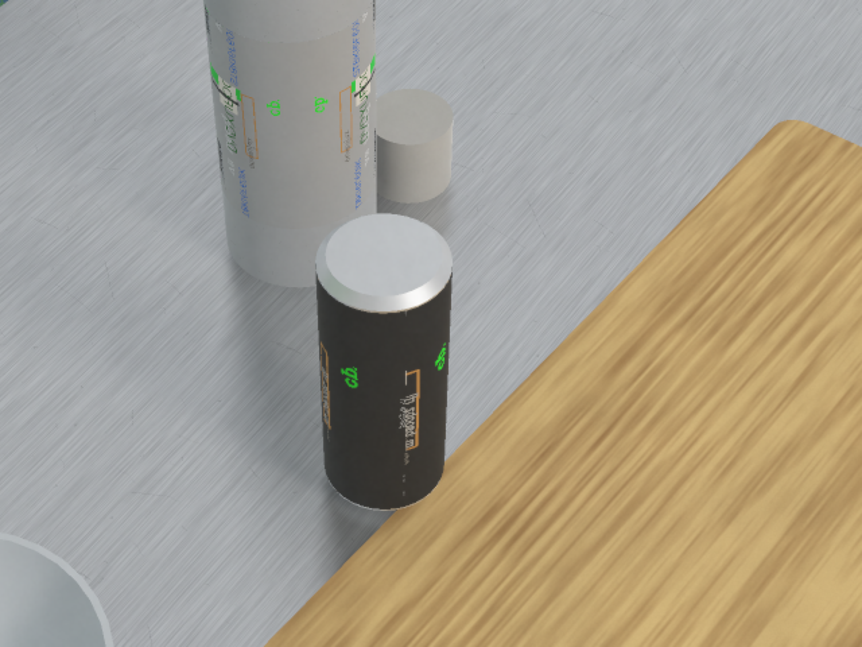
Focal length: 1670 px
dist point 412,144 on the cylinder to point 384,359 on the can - 208 mm
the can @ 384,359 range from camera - 650 mm
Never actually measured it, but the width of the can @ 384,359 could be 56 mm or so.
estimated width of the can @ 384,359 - 51 mm
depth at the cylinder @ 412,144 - 830 mm
